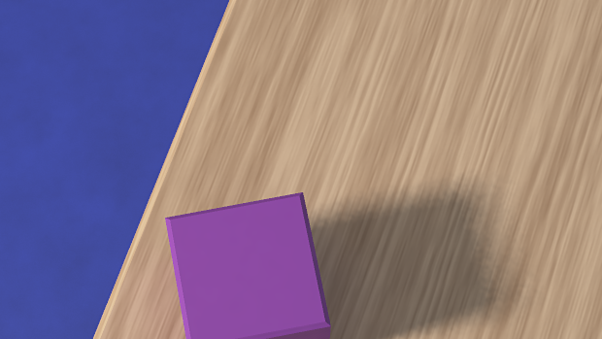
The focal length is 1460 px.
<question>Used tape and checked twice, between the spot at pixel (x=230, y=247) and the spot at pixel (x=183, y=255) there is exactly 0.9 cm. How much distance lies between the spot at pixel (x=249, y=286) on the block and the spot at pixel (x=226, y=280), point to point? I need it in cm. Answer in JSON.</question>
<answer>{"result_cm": 0.4}</answer>
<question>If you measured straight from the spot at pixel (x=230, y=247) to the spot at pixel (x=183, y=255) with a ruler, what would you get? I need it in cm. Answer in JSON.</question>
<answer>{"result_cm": 0.9}</answer>
